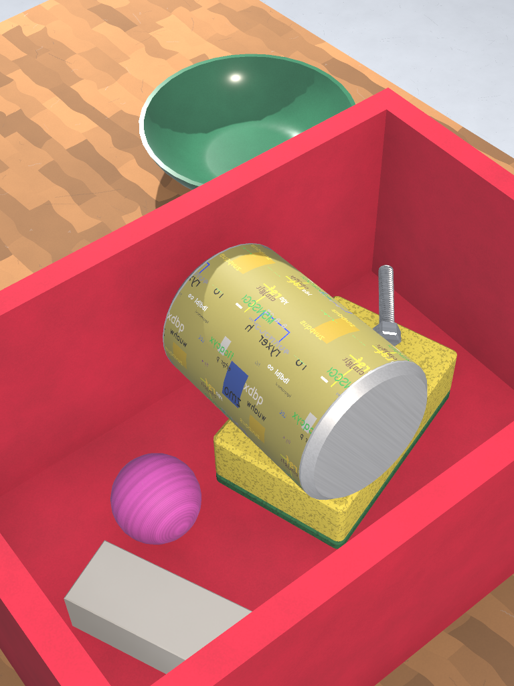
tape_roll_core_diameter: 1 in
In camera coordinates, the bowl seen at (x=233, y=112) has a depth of 28.8 in.
